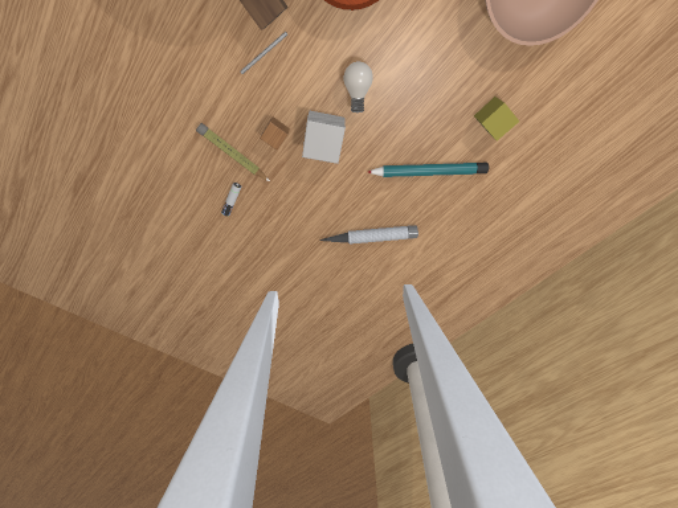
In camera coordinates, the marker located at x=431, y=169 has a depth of 41.7 cm.
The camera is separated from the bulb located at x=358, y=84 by 34.9 cm.
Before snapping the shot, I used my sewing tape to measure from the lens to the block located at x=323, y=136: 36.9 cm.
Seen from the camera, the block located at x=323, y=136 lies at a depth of 36.9 cm.
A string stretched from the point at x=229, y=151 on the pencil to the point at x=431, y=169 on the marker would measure 22.6 cm.
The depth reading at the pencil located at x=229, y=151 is 40.6 cm.
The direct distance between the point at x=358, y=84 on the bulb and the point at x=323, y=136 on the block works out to 5.9 cm.
